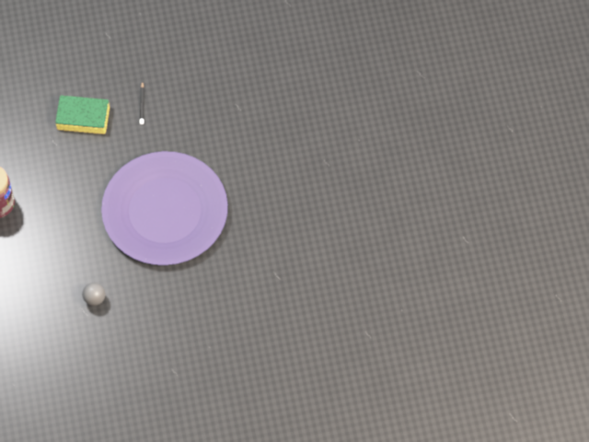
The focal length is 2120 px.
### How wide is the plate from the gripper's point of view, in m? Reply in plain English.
That'd be about 0.24 m.

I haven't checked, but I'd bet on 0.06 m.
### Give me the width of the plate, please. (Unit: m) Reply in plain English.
roughly 0.24 m

